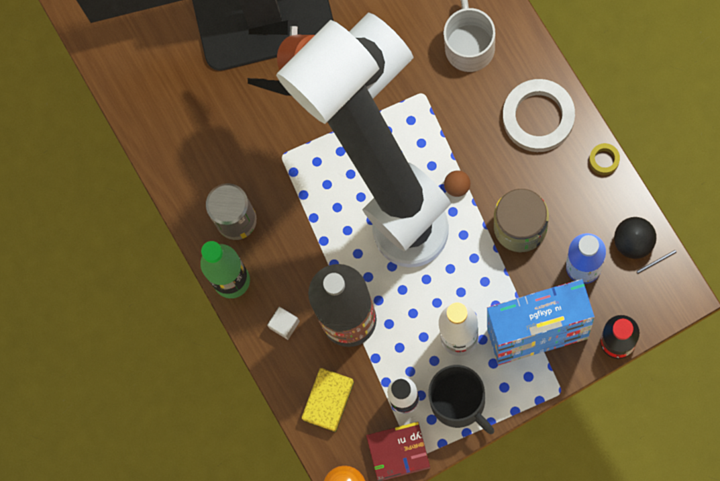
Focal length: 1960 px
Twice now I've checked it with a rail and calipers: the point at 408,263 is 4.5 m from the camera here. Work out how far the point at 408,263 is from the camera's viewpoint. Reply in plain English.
4.5 m.
